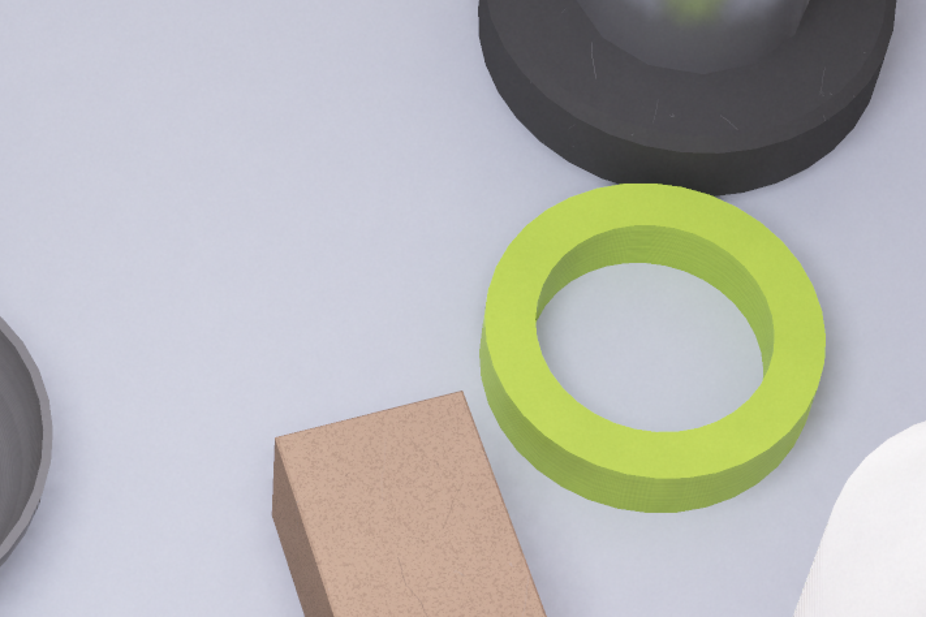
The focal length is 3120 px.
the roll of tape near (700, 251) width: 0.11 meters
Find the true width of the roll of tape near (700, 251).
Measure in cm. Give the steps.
True size = 11.0 cm (given)
There's nothing to calculate: the width is 11.0 cm.
